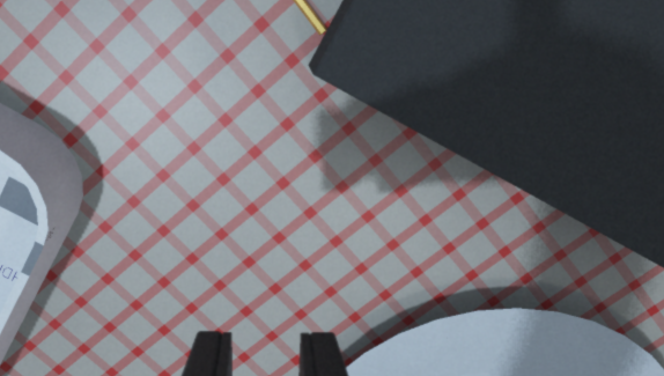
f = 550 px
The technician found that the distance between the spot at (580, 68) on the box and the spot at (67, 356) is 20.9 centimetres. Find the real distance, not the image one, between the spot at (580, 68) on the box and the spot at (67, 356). 20.9 centimetres
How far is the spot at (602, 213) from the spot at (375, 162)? roughly 7.3 centimetres
